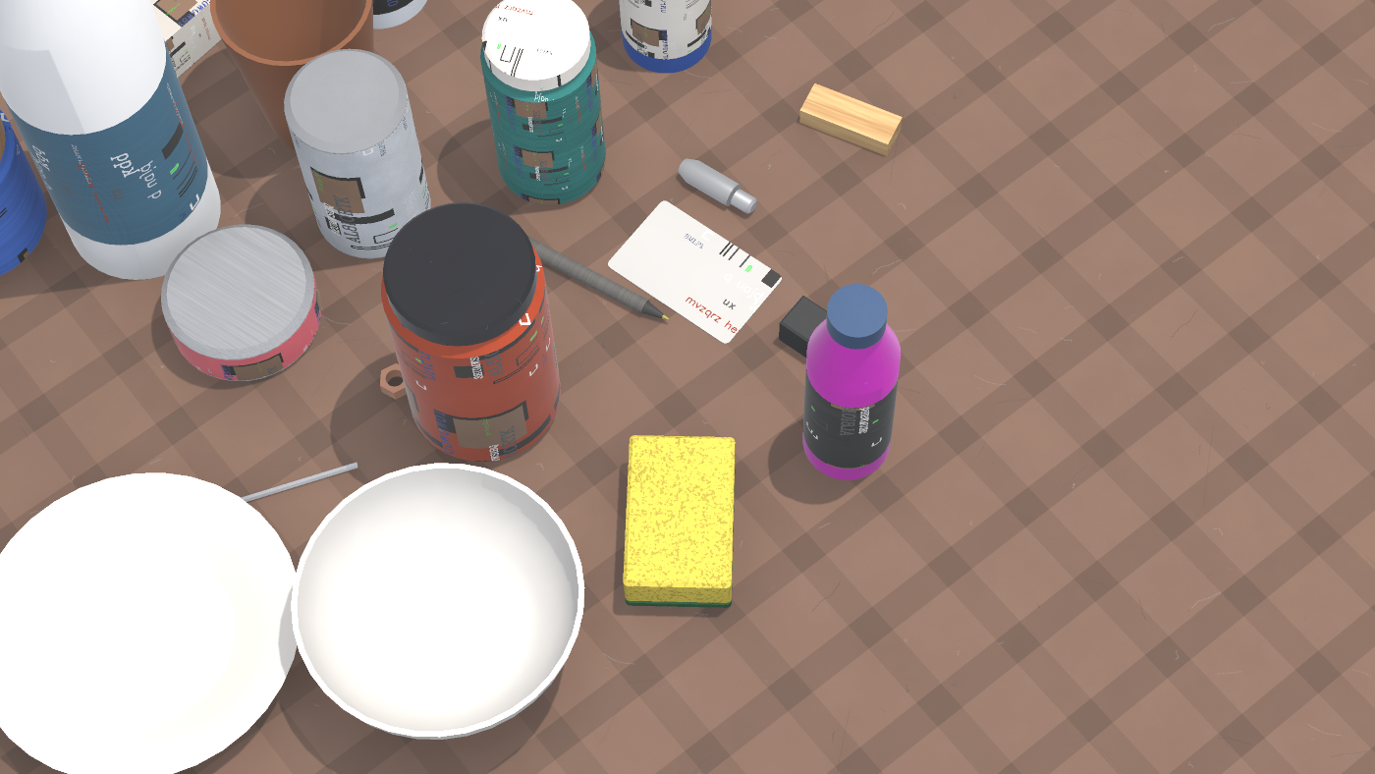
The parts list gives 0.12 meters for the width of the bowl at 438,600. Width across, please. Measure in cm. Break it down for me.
Real span ~ 12.0 cm, as given
There's nothing to calculate: the width is 12.0 cm.
